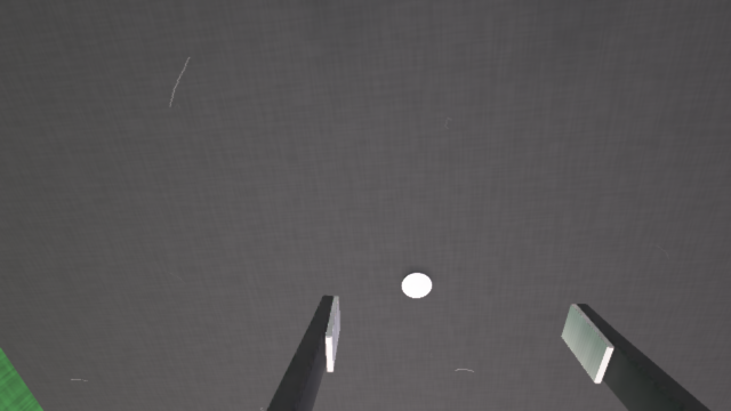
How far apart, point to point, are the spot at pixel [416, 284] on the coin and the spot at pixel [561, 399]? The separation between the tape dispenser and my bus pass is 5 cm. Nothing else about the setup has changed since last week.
That's roughly 17.1 cm.
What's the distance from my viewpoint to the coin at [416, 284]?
It's about 22.9 cm away.
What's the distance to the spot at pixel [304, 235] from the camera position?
The depth is 22.1 cm.
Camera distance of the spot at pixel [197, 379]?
28.1 cm from the camera.
